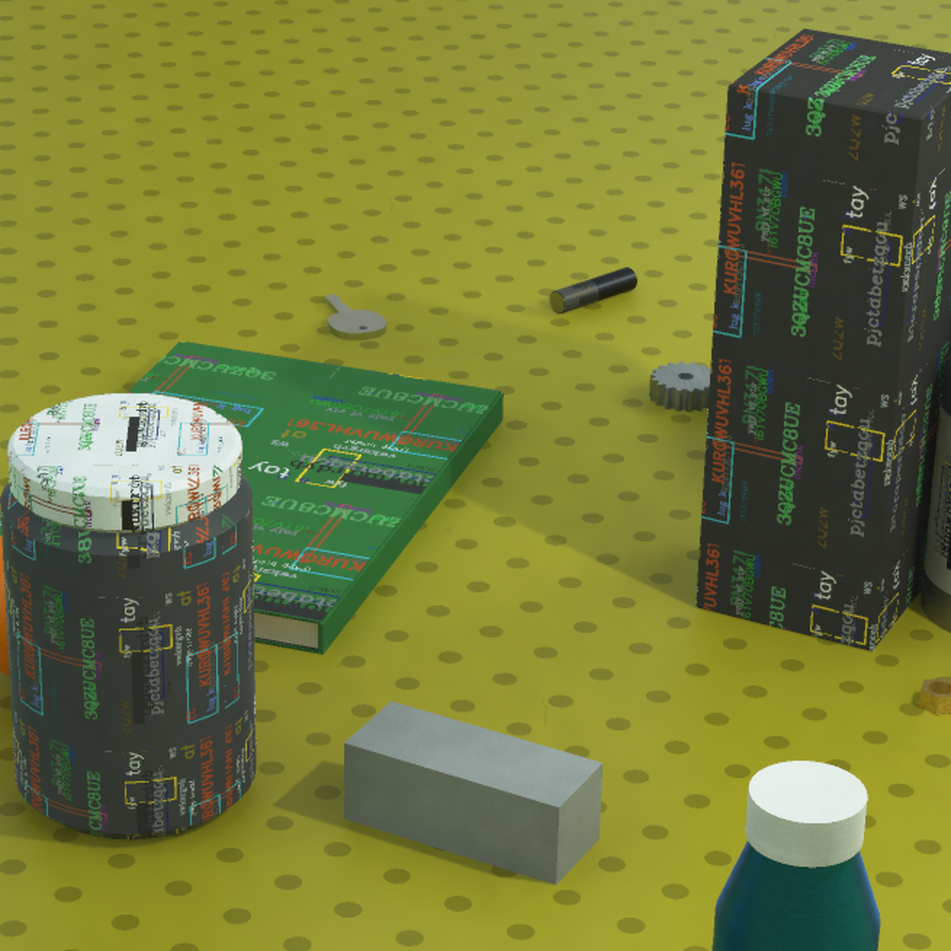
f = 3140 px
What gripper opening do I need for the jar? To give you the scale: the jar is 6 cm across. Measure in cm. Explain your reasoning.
Physical span ≈ 6.0 cm (as stated)
Answer: 6.0 cm
